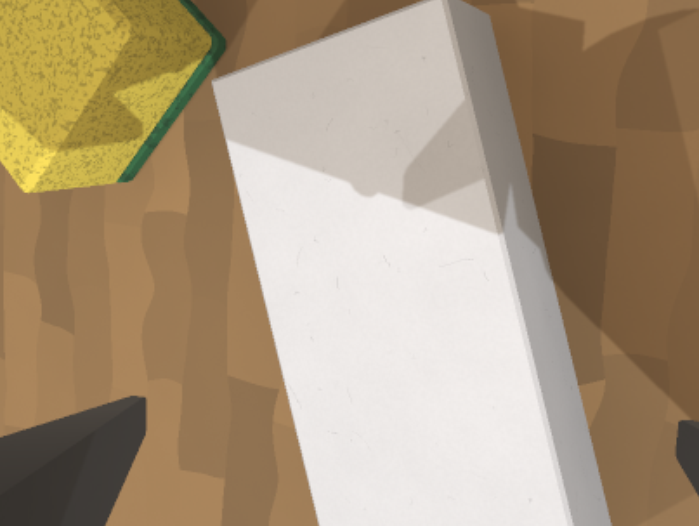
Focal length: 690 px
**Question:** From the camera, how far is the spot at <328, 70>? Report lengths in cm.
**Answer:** 14

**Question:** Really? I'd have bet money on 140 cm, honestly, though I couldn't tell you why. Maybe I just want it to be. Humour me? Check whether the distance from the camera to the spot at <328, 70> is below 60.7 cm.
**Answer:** Yes.

